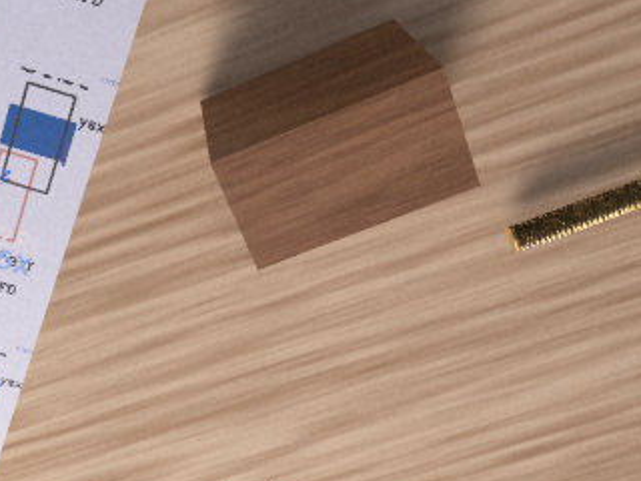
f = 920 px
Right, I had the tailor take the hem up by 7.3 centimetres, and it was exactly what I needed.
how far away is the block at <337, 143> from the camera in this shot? Around 20.8 centimetres
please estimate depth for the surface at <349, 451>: Around 30.6 centimetres
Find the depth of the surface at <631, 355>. Around 30.4 centimetres
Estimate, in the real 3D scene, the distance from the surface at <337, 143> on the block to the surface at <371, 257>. Around 7.2 centimetres
